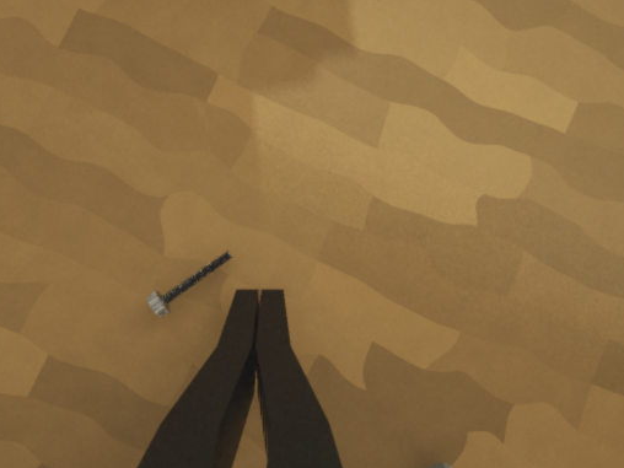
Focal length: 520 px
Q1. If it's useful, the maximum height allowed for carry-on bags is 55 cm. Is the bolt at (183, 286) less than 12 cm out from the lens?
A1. No.

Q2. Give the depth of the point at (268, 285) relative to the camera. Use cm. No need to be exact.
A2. 15 cm.

